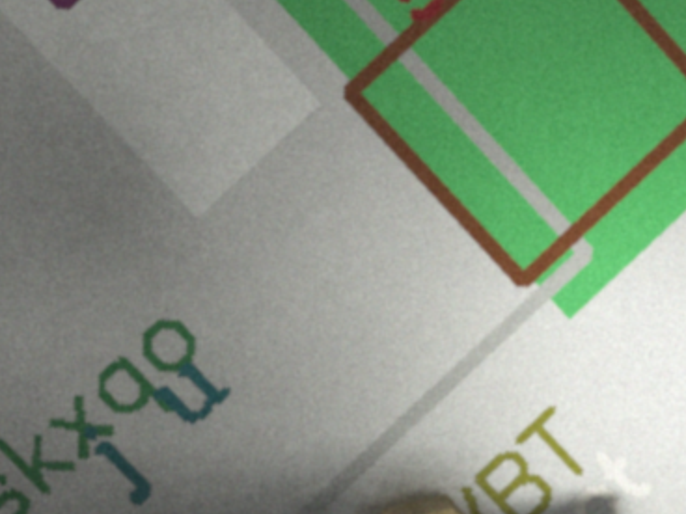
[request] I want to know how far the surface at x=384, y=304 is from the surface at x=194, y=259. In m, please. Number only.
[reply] 0.032
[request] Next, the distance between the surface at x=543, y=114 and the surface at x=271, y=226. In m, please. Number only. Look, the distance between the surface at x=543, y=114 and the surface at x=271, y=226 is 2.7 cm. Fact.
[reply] 0.027
